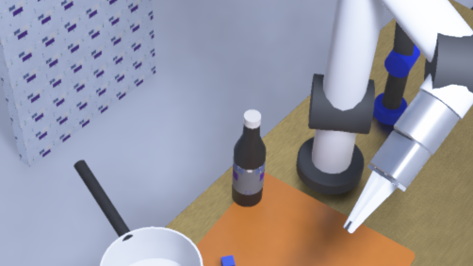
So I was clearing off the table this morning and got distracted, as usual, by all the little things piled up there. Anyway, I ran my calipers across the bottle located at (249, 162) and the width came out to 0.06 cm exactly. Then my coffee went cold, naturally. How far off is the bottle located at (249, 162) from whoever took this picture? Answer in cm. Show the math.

0.06 cm can't be right, so I'll go by the picture.
True size ≈ 5.7 cm
Opposite edges: (234, 157), (265, 159)
Size in pixels = sqrt((265 - 234)^2 + (159 - 157)^2) = 31 px
Focal length ≈ 870 px
Distance from the camera = focal length * true size / size in pixels = 870 * 5.7 / 31 = 160.0 cm
